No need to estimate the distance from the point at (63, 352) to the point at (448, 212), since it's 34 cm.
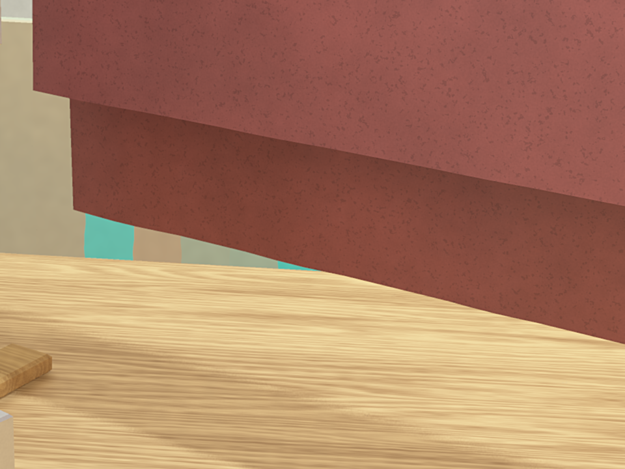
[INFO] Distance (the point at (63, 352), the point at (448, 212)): 34 cm
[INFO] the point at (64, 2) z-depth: 57 cm
